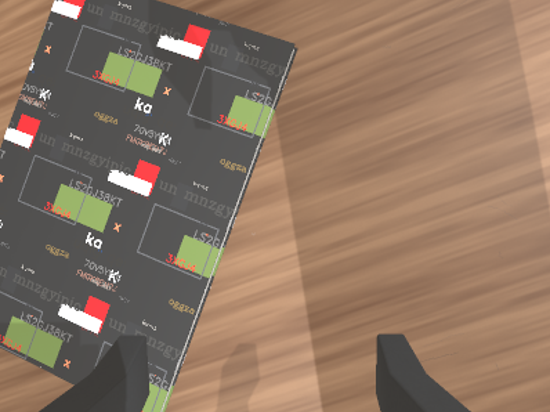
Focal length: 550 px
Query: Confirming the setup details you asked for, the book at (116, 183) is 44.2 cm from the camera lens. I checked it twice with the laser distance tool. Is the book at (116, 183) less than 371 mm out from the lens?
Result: No.
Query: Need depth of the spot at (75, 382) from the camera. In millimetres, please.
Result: 450 mm.
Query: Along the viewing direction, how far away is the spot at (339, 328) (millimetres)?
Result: 417 mm.
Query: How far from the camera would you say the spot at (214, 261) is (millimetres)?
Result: 424 mm.
